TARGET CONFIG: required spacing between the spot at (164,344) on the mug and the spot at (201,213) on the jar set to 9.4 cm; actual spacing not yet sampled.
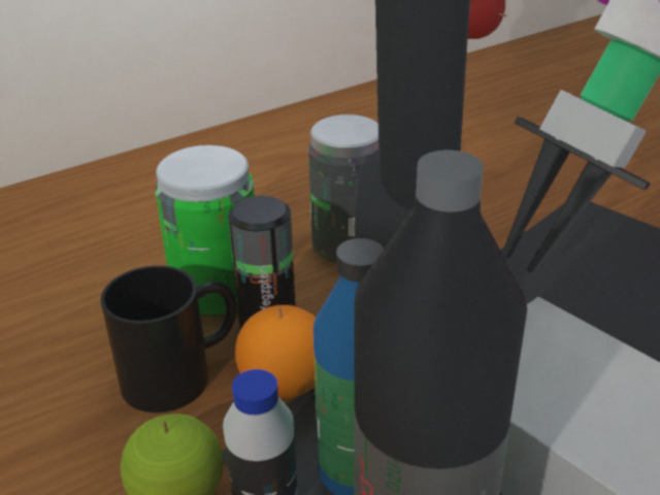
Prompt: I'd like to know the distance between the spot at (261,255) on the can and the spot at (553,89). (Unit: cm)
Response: Straight line: 70.1 cm.

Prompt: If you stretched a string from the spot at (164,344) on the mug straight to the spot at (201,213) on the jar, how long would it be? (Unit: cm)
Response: About 12.8 cm apart.

